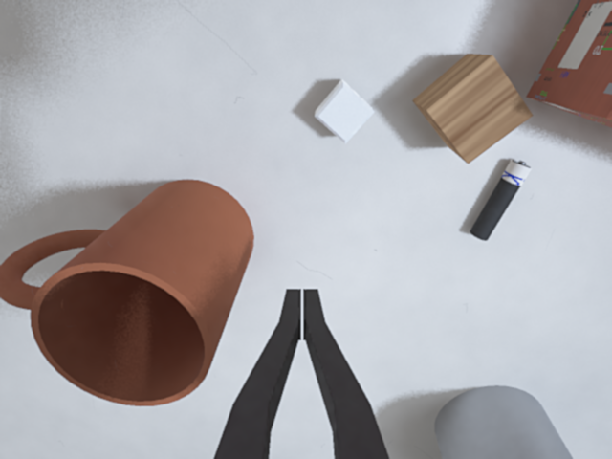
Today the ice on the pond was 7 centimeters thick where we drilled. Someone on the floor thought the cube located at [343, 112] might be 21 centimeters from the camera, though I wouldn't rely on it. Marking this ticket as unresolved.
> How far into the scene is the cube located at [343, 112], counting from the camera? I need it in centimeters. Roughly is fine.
roughly 18 centimeters
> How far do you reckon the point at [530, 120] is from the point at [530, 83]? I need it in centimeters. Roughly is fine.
roughly 2 centimeters
